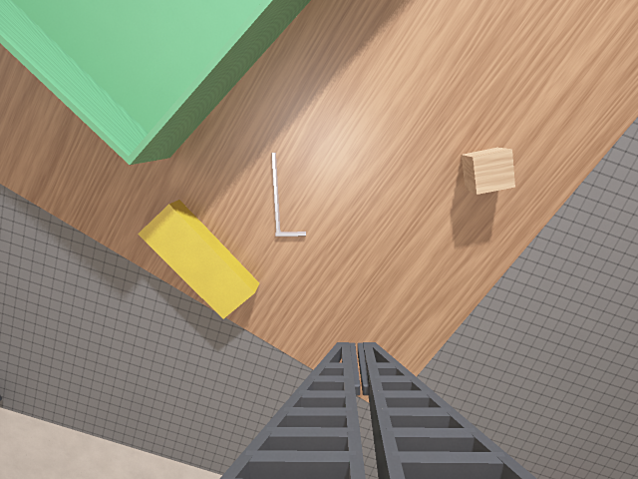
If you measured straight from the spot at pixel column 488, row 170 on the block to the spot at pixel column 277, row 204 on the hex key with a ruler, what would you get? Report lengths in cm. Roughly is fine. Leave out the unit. 13
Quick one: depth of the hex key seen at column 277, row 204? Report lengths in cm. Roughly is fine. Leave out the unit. 26
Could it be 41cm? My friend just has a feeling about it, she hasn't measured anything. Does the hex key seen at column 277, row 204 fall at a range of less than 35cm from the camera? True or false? True
